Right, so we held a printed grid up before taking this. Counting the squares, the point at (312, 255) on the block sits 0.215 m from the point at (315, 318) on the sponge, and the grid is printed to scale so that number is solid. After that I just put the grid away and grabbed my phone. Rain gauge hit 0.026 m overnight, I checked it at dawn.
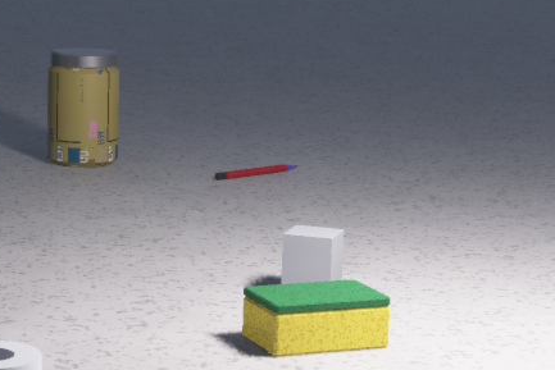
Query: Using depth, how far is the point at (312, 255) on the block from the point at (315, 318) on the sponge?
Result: 0.215 m
